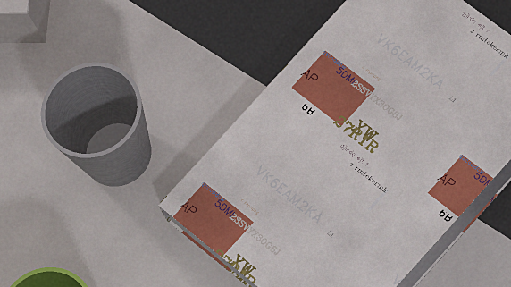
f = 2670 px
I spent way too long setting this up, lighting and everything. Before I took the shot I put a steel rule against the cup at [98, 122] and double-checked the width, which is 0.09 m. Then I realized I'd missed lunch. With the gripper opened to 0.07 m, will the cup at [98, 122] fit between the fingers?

no

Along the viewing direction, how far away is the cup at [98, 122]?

2.49 m

